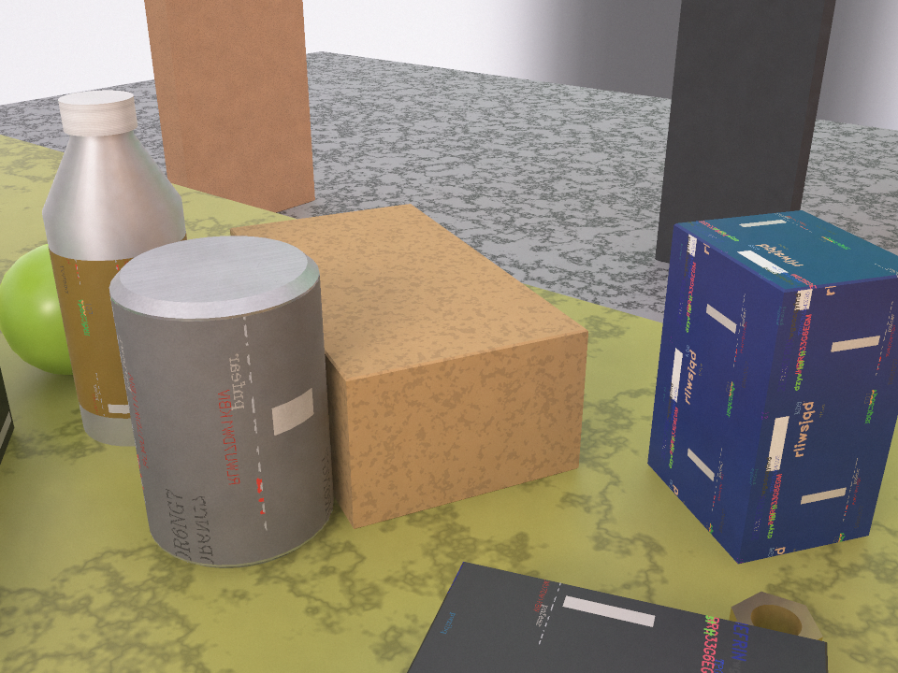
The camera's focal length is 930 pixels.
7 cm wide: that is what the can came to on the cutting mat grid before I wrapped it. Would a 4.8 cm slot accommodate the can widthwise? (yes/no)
no
